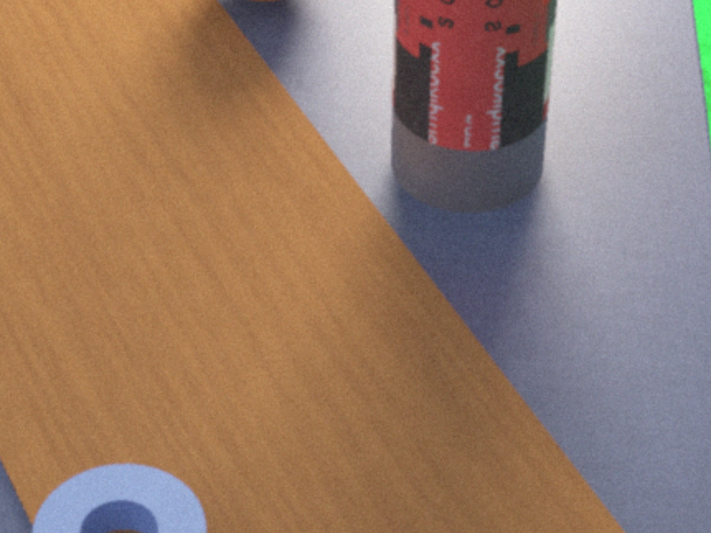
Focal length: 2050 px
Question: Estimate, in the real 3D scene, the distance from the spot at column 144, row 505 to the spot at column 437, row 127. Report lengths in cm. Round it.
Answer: 24 cm

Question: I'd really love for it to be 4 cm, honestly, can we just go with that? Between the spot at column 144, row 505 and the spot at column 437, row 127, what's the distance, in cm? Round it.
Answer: 24 cm

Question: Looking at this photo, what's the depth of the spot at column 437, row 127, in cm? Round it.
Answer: 97 cm

